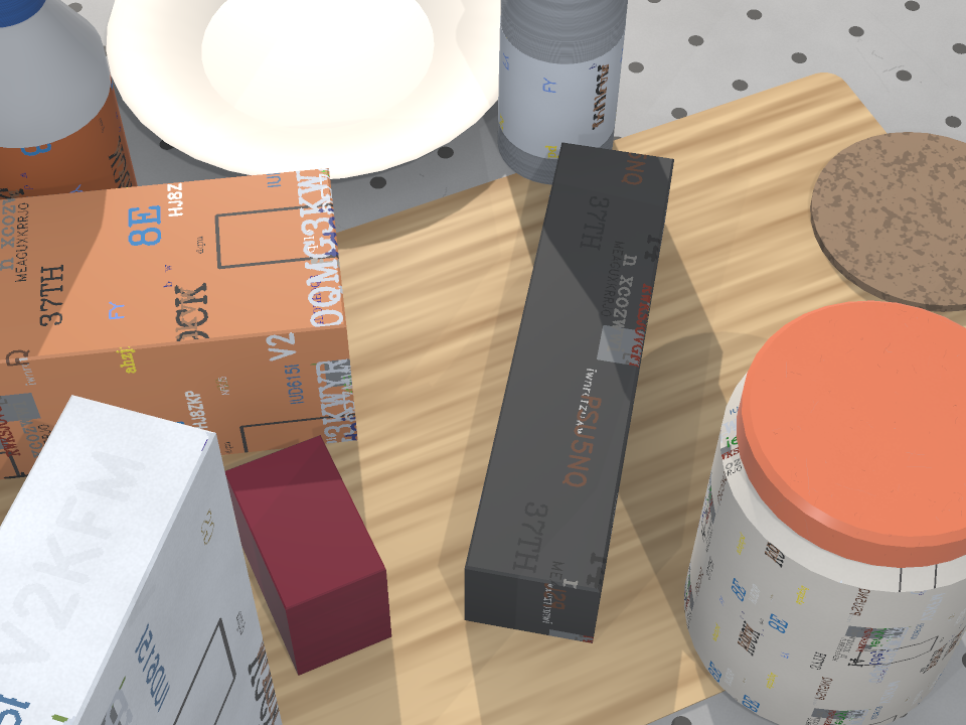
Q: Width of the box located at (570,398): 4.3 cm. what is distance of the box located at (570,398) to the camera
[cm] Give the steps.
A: Physical span = 4.3 cm (from the question)
Opposite edges: (507, 379), (633, 401)
Apparent span = sqrt((633 - 507)**2 + (401 - 379)**2) = 128 px
Focal length ~ 1640 px
Distance from the camera = focal length * physical span / apparent span = 1640 * 4.3 / 128 = 55.1 cm
